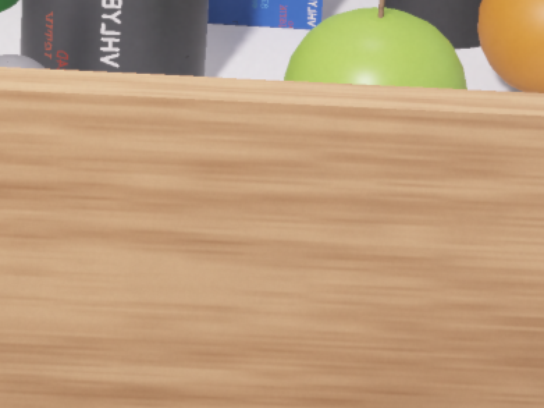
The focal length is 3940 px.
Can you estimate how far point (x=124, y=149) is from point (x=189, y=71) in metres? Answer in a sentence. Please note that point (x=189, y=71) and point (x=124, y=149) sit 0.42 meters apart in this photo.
I get 0.42 meters.
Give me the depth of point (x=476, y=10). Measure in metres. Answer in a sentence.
It's 1.74 meters away.
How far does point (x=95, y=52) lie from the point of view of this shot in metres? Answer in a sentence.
The camera is 1.64 meters from point (x=95, y=52).
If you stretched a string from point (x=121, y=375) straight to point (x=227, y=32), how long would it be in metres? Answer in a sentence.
I get 0.49 meters.
